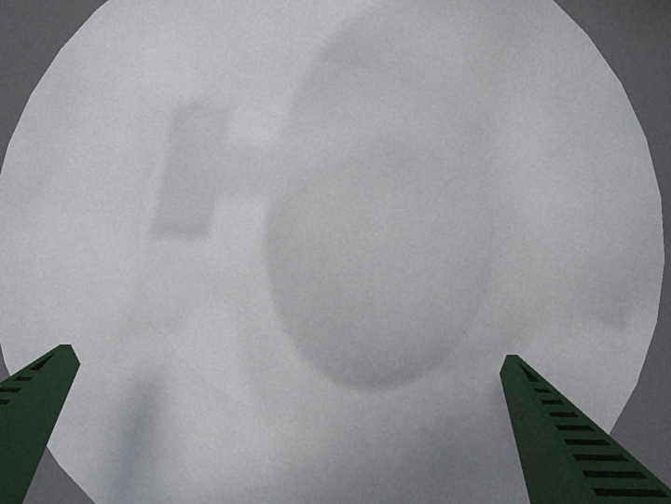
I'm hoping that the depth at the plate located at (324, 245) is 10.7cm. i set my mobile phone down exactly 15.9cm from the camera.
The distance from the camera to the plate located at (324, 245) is 14.4cm.
